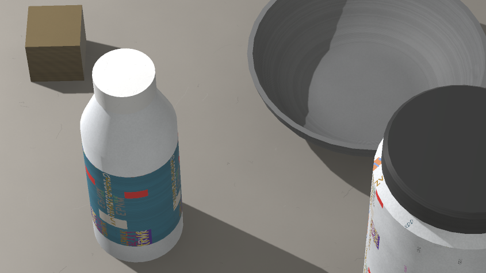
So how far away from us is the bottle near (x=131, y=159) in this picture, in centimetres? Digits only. 76.7
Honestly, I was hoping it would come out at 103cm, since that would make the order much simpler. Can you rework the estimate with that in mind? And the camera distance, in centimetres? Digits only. 76.7
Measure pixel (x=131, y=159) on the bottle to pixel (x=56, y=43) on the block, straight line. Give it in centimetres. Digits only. 14.7
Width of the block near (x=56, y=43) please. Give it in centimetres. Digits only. 3.4
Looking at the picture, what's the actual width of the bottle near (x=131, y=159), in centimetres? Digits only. 4.7
